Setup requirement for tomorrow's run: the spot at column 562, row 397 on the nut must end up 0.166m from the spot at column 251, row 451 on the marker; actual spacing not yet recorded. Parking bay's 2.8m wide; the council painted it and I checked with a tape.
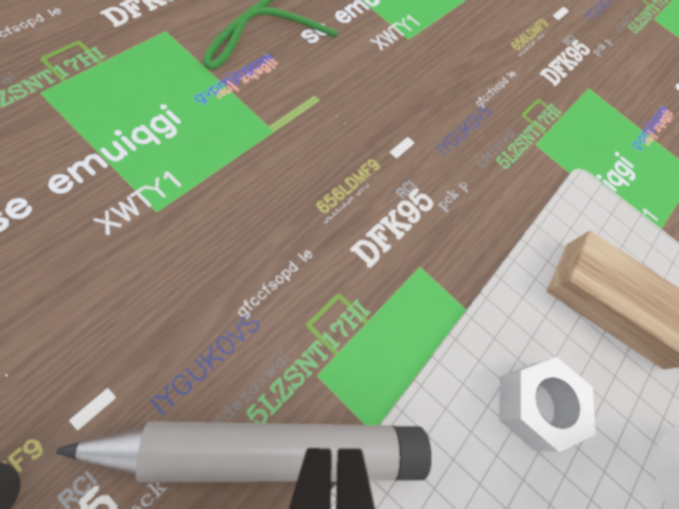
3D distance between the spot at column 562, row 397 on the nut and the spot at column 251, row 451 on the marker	0.132m
